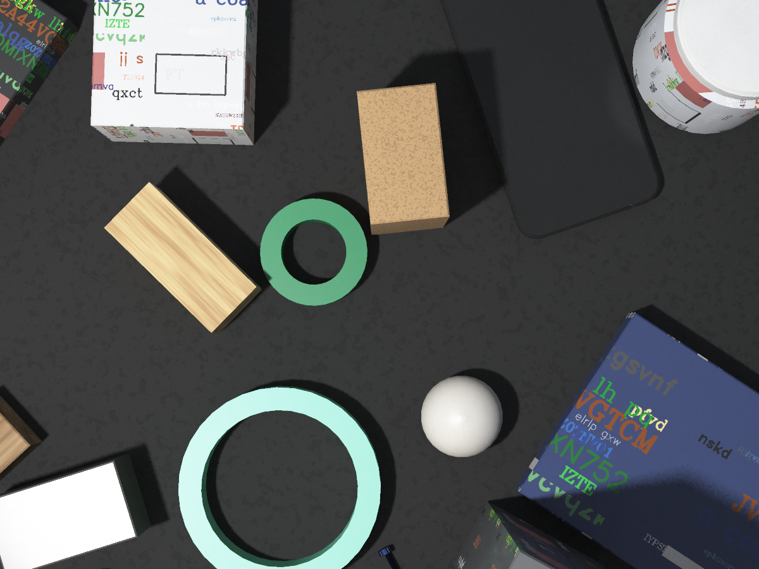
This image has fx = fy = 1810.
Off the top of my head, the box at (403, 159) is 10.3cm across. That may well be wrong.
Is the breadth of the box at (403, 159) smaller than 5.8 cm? yep
